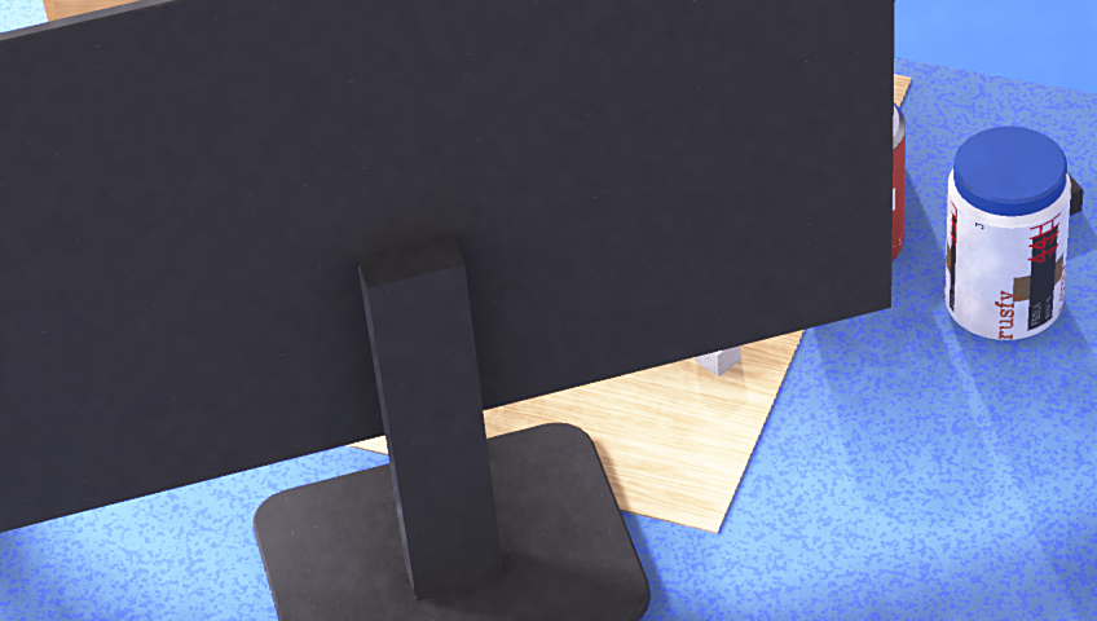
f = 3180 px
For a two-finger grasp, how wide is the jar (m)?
About 0.07 m.

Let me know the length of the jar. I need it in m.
I'd say 0.14 m.

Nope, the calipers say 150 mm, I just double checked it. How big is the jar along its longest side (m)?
It's 0.15 m long.

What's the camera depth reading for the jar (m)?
The depth is 2.13 m.

